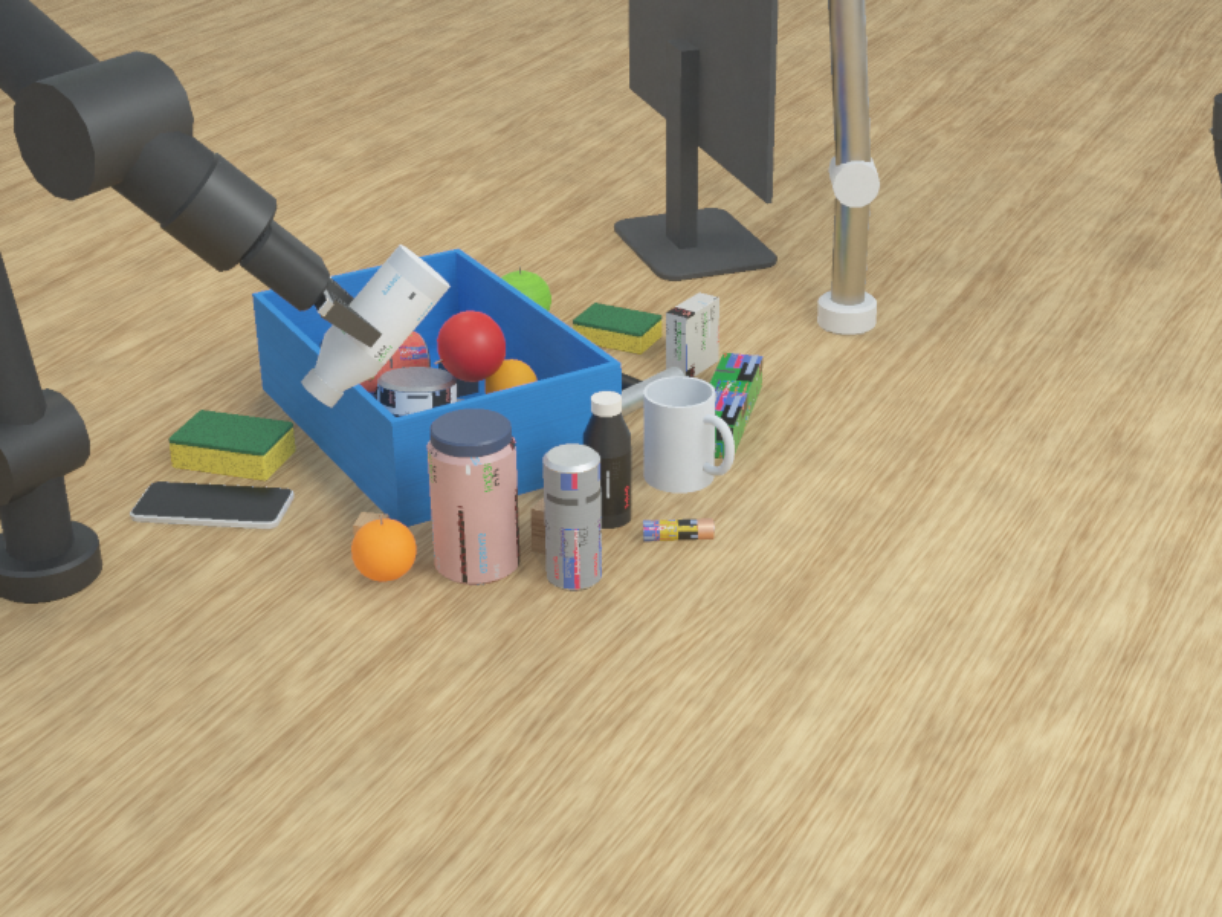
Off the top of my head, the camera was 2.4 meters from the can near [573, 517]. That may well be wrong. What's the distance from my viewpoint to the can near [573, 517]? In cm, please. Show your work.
Real span ~ 5.1 cm
Opposite edges: (545, 518), (600, 517)
Span in the image = sqrt((600 - 545)**2 + (518 - 517)**2) = 55 px
Focal length ~ 1870 px
Depth = focal length * real span / span in the image = 1870 * 5.1 / 55 = 173.4 cm
